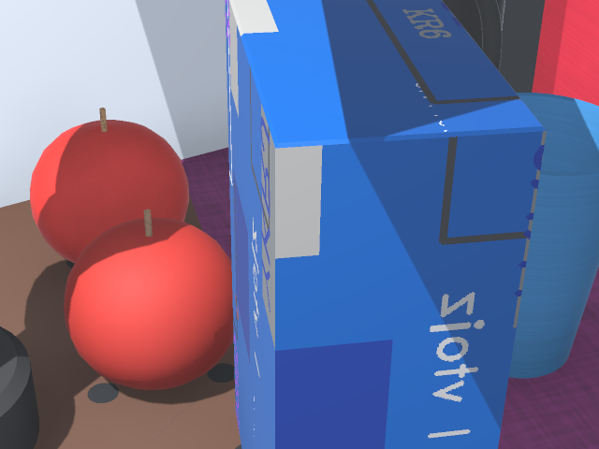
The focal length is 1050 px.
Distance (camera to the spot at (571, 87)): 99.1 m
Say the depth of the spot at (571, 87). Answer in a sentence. Roughly 99.1 centimetres. The 99.1 m figure must have the wrong number or unit.
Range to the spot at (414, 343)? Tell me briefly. Approximately 25.4 centimetres.
